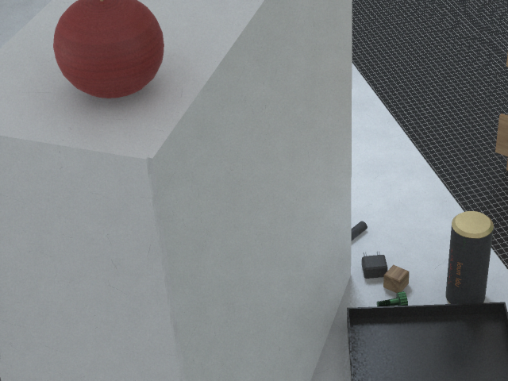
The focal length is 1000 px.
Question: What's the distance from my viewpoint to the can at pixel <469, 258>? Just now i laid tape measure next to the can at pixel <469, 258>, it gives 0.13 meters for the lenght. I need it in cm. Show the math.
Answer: Actual size ≈ 13.0 cm (your figure)
Opposite edges: (465, 302), (473, 211)
Size in the image = √((473 - 465)² + (302 - 211)²) = 91 px
Distance = focal length × actual size / size in the image = 1000 × 13.0 / 91 = 142.9 cm
